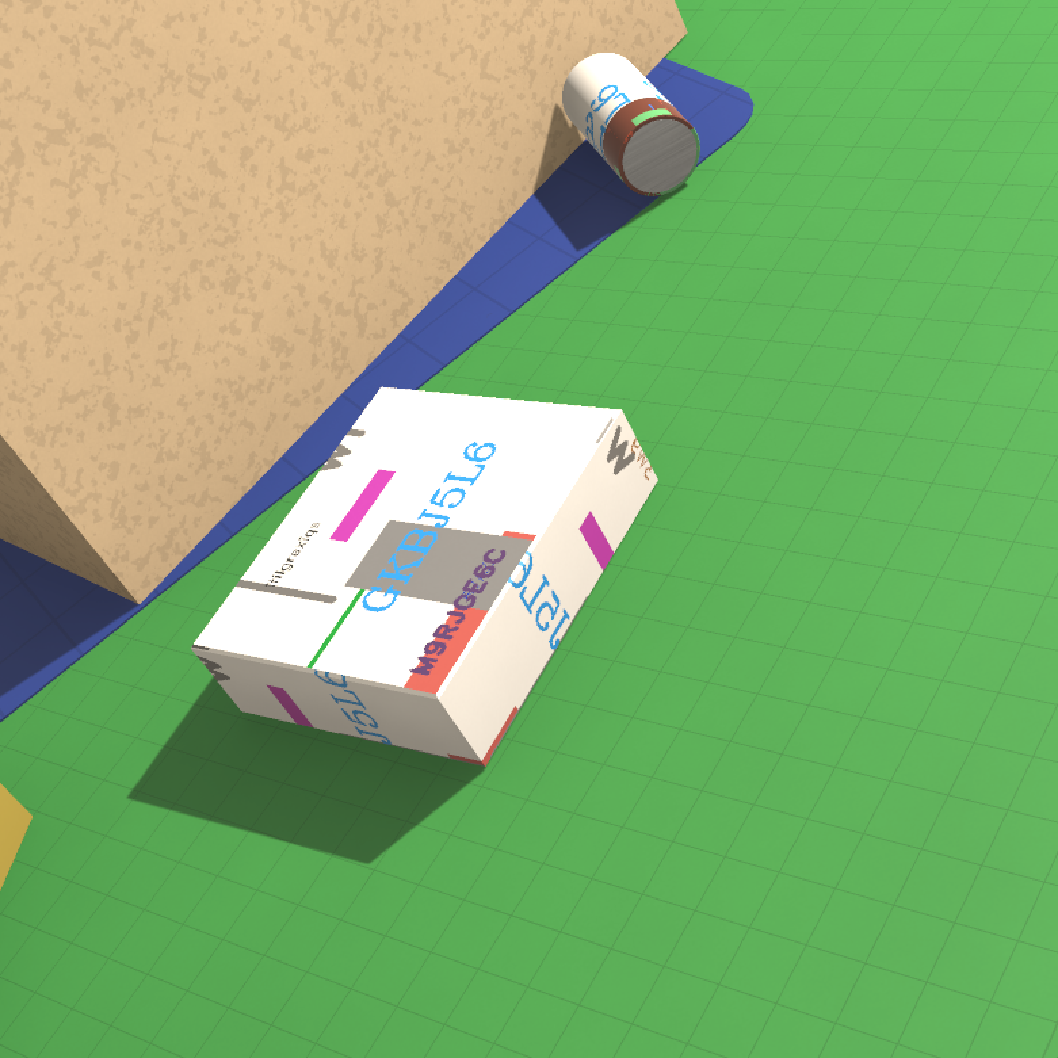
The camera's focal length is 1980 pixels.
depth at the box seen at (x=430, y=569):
467mm.
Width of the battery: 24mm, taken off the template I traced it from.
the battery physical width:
24mm.
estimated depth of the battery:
561mm.
